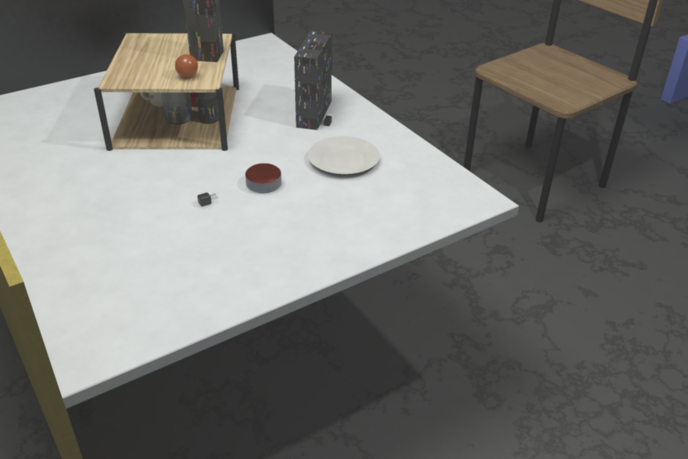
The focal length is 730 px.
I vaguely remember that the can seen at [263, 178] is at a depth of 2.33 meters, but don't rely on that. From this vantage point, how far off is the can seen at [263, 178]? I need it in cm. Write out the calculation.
Actual size ≈ 8.4 cm
Edges: (245, 177), (281, 177)
Size in pixels = 281 − 245 = 36 px
Distance = focal length × actual size ÷ size in pixels = 730 × 8.4 ÷ 36 = 170.3 cm
